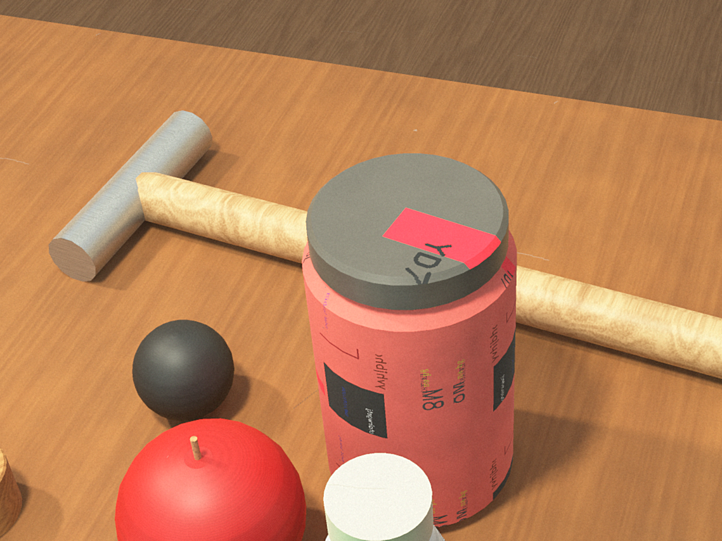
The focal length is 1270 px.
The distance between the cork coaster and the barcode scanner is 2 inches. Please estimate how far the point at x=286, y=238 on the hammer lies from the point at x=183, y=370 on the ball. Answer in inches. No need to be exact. 4
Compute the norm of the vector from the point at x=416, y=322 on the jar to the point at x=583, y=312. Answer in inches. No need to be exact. 6
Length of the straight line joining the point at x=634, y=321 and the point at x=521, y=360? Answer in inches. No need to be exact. 2
